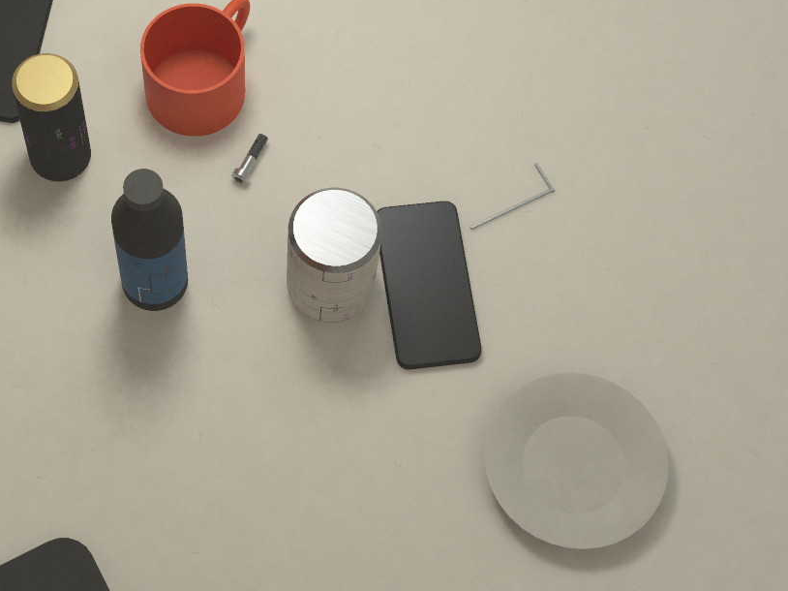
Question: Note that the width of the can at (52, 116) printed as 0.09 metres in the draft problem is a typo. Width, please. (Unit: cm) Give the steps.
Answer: Distance from the camera ≈ 153.6 cm
Endpoints: (20, 123), (83, 111)
Size in pixels = √((83 − 20)² + (123 − 111)²) = 64 px
Focal length ≈ 1890 px
True size = distance from the camera × size in pixels / focal length = 153.6 × 64 / 1890 = 5.2 cm
